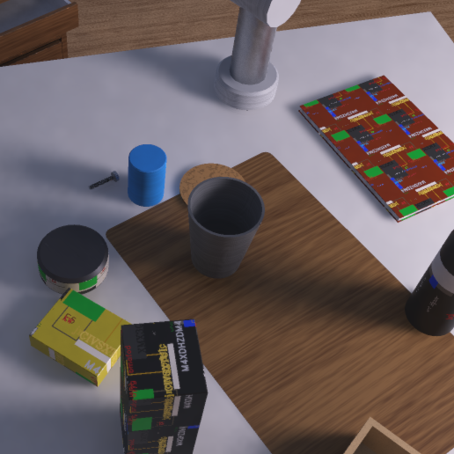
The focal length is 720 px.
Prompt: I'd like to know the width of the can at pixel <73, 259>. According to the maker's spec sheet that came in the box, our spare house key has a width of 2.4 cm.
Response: 8.3 cm.

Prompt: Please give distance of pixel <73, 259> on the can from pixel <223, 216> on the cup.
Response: 19.1 cm.

